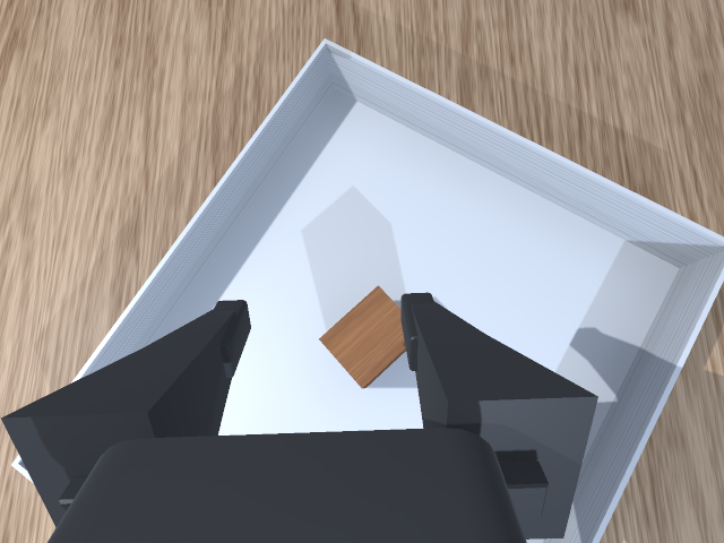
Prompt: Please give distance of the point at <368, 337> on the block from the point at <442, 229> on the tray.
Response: They're about 10.4 centimeters apart.

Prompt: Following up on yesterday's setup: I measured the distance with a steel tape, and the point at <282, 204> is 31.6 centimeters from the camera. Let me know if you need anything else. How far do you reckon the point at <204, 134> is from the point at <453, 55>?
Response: It comes to 19.3 centimeters.

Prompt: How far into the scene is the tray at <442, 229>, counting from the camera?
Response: The camera is 30.6 centimeters from the tray at <442, 229>.

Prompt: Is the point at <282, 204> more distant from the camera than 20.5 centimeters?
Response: yes

